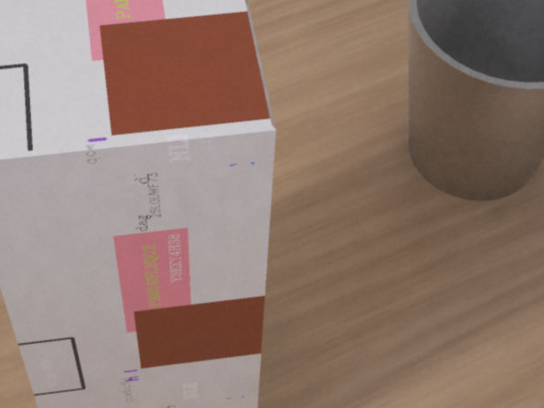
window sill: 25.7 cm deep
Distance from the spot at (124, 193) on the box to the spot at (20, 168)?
approximately 2.5 cm
